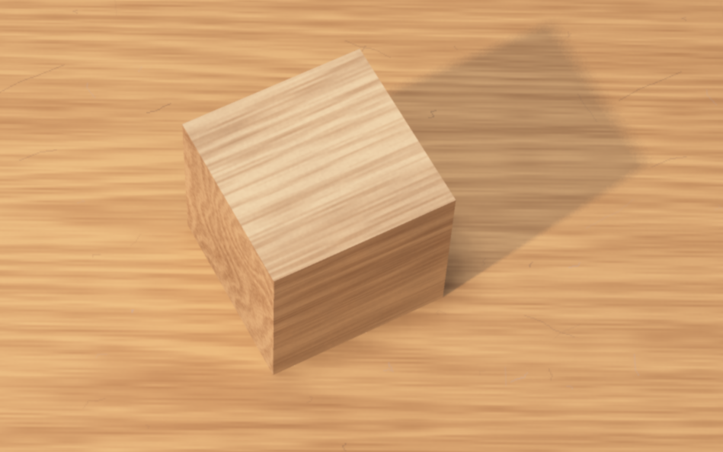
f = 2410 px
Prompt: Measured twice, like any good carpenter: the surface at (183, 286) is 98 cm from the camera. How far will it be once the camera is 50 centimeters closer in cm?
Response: 48 centimeters

